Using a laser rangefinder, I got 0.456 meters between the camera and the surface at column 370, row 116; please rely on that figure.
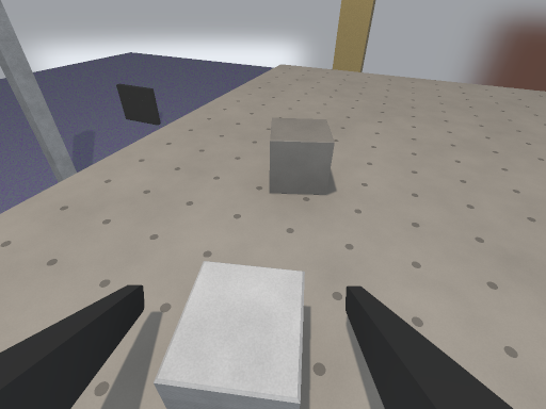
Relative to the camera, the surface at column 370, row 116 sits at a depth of 0.456 meters.
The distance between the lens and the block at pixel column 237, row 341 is 0.121 meters.
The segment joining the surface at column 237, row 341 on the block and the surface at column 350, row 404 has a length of 0.065 meters.
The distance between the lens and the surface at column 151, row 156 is 0.333 meters.
